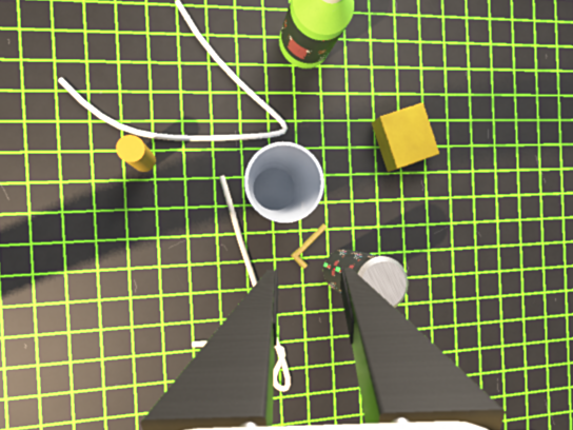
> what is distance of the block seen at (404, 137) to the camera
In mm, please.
Looks like 514 mm.
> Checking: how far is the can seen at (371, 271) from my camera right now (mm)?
It's 394 mm away.
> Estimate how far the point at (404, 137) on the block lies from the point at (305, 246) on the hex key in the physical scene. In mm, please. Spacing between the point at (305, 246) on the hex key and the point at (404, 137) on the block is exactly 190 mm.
I'll go with the given 190 mm.
